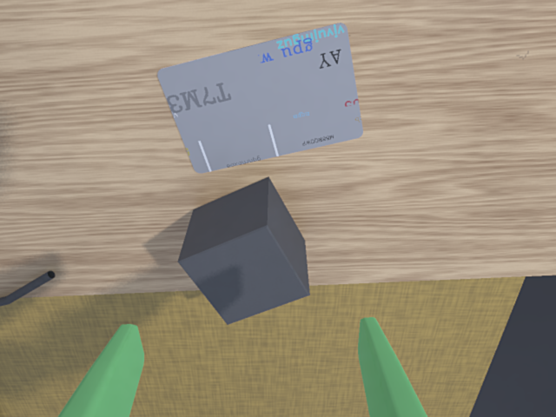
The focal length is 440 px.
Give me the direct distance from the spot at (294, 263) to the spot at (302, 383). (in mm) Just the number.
149
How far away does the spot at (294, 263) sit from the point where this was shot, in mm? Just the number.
207
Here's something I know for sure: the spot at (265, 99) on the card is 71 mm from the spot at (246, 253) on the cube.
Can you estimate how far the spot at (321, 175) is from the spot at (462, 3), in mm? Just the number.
97
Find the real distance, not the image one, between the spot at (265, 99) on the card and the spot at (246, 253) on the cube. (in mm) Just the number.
71
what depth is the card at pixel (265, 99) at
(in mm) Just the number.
204
